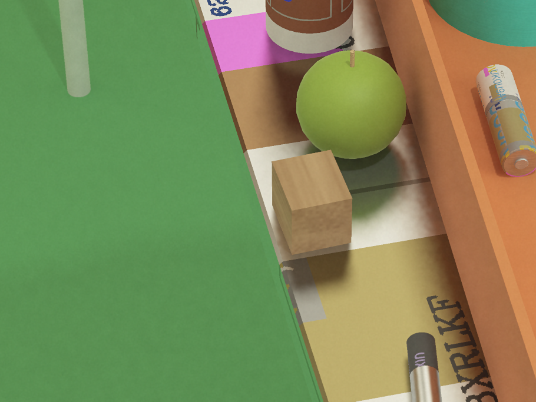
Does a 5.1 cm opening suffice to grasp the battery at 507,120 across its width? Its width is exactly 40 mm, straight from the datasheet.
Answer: Yes.
